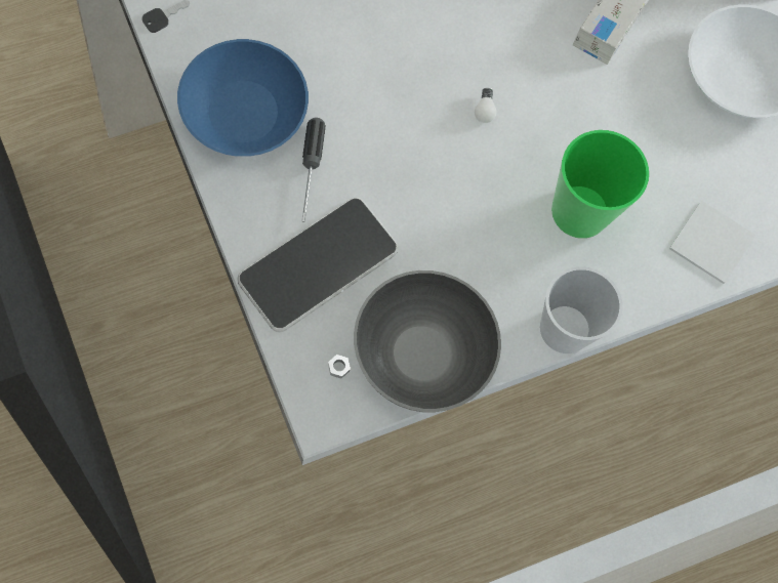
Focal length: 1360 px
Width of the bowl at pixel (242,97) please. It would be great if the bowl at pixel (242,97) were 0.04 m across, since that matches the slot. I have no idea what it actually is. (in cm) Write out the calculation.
Distance ~ 139.6 cm
Edges: (177, 97), (308, 97)
Span in the image = 308 - 177 = 131 px
Physical span = distance * span in the image / focal length = 139.6 * 131 / 1360 = 13.4 cm
